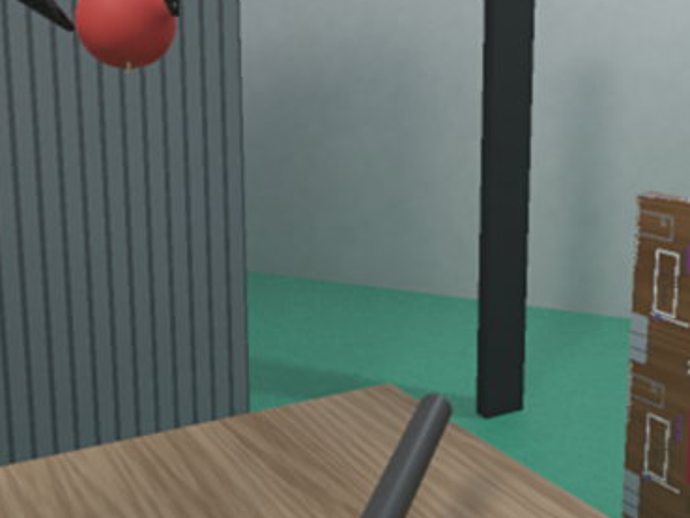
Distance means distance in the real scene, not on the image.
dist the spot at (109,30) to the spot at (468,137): 2661 millimeters.
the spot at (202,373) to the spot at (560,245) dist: 1808 millimeters.
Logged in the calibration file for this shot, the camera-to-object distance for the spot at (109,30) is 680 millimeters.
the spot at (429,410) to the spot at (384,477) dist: 66 millimeters.
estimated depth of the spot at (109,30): 680 millimeters.
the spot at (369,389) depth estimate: 787 millimeters.
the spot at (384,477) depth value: 514 millimeters.
